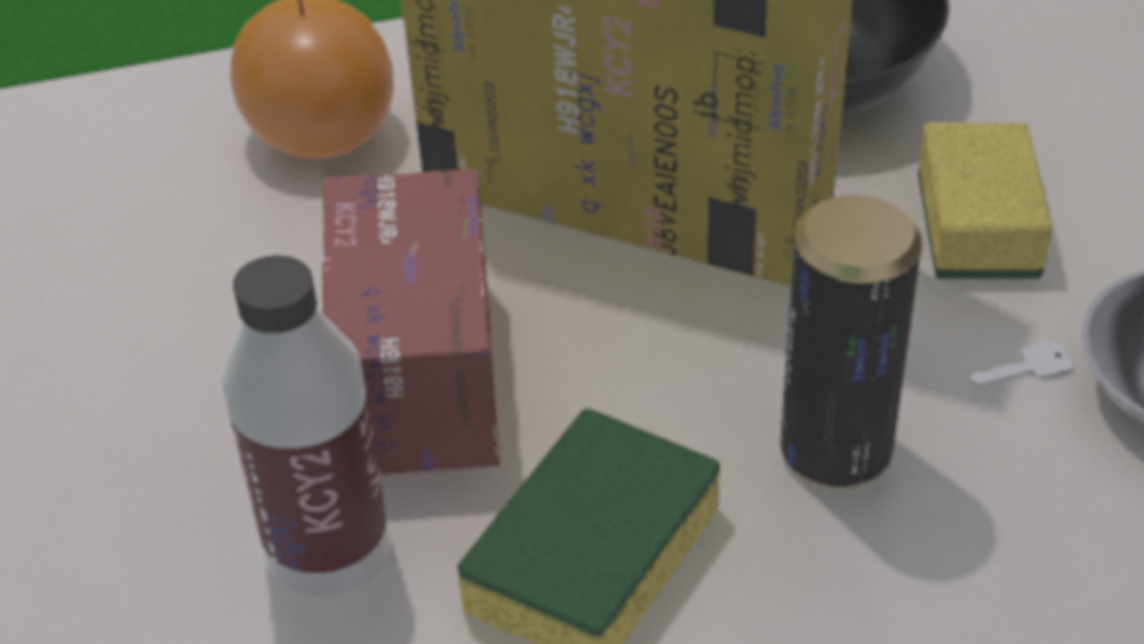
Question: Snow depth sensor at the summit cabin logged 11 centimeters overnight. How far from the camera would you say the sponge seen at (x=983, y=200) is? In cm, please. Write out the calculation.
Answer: Real size ~ 6.2 cm
Opposite edges: (923, 202), (1046, 198)
Apparent size = sqrt((1046 - 923)**2 + (202 - 198)**2) = 123 px
Focal length ~ 1910 px
Depth = focal length * real size / apparent size = 1910 * 6.2 / 123 = 96.3 cm
